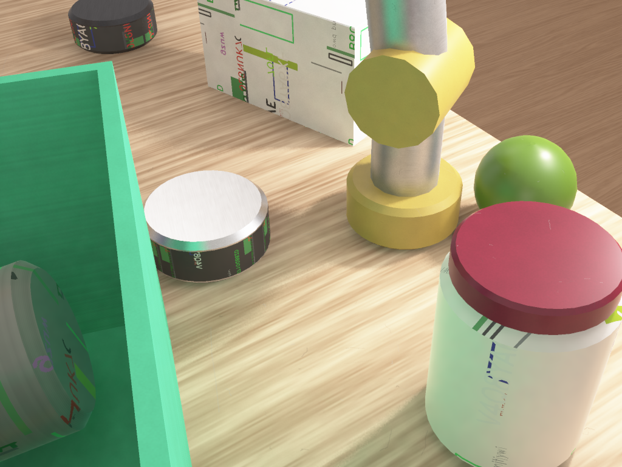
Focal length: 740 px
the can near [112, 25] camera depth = 28.2in
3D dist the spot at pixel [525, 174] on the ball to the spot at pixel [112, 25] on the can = 17.5in
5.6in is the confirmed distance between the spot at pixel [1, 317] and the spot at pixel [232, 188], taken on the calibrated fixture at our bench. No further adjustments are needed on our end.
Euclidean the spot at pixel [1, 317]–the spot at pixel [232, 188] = 5.6in
